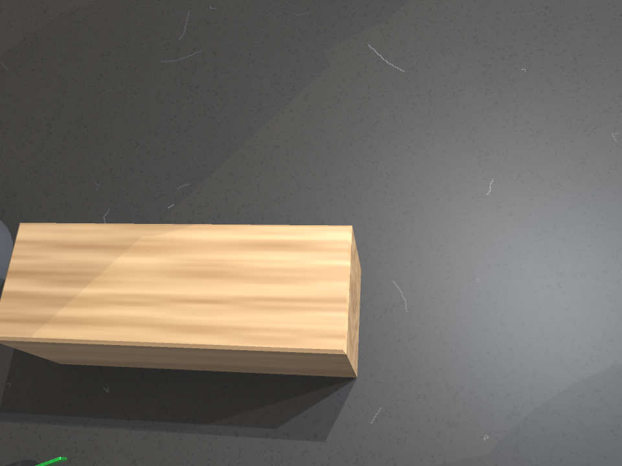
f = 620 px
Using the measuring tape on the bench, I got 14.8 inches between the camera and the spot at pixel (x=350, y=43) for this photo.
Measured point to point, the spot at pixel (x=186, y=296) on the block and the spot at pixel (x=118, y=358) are 2.4 inches apart.
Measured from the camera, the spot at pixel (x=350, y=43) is 14.8 inches away.
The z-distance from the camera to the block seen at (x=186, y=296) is 10.3 inches.
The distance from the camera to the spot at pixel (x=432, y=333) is 12 inches.
